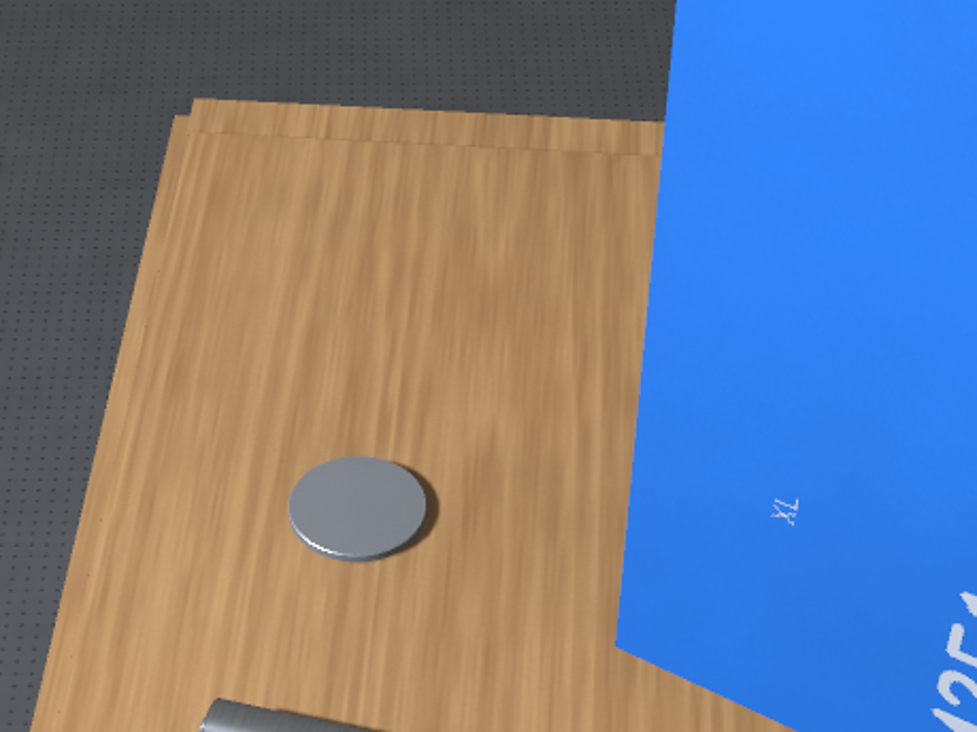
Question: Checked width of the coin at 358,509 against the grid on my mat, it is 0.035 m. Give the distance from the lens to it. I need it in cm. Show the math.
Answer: Actual size = 3.5 cm (from the question)
Opposite edges: (290, 508), (426, 508)
Apparent size = 426 − 290 = 136 px
Focal length ≈ 2450 px
Distance = focal length × actual size ÷ apparent size = 2450 × 3.5 ÷ 136 = 63.1 cm
